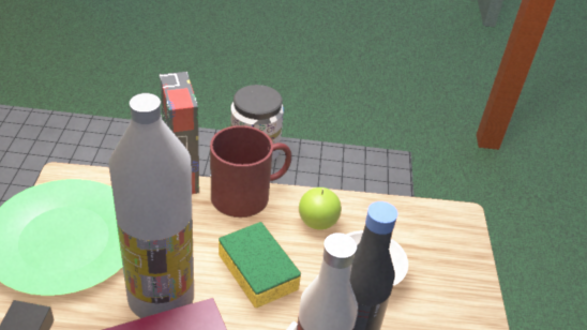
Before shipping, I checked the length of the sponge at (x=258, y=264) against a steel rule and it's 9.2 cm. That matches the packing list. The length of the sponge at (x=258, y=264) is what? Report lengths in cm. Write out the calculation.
Physical size: about 9.2 cm, as given
So the length is 9.2 cm.
